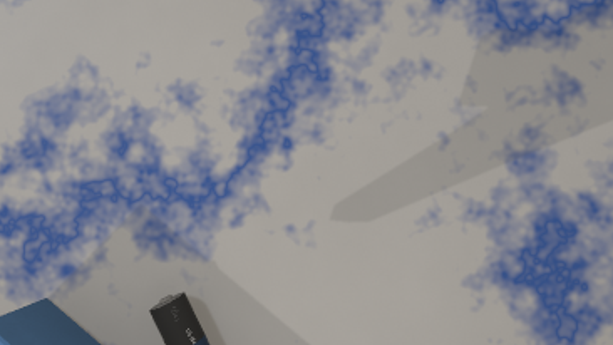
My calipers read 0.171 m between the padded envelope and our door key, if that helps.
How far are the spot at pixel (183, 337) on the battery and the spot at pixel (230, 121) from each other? Just about 0.081 m.
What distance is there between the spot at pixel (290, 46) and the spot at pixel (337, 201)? About 0.062 m, straight-line.
